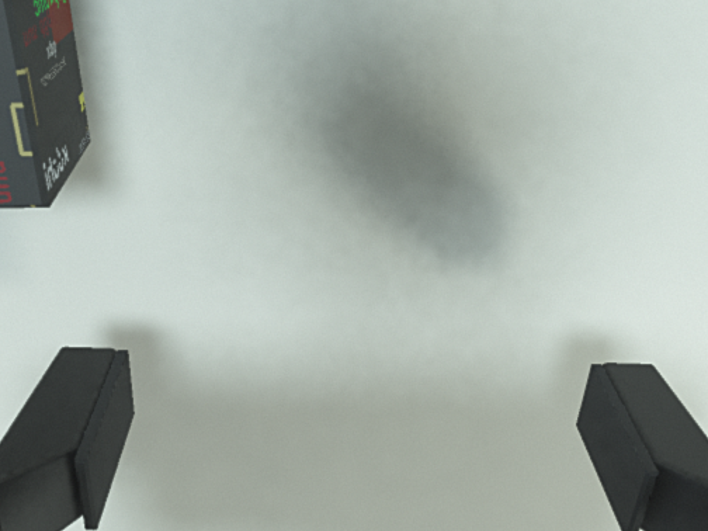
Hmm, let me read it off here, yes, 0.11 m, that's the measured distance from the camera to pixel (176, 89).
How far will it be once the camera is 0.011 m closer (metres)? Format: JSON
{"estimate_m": 0.099}
